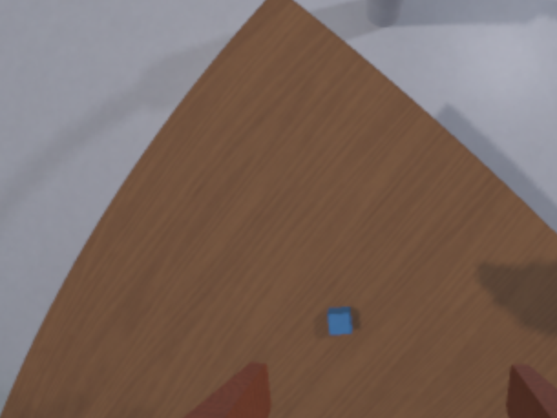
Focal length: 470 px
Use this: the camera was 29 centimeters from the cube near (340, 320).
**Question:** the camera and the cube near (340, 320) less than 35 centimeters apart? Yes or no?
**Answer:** yes

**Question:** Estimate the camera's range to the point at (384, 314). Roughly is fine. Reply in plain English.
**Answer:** The camera is 30 centimeters from the point at (384, 314).

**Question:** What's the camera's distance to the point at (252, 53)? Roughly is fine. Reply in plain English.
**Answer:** The depth is 29 centimeters.

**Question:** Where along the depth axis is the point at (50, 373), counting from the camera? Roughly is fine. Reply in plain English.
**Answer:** The camera is 36 centimeters from the point at (50, 373).

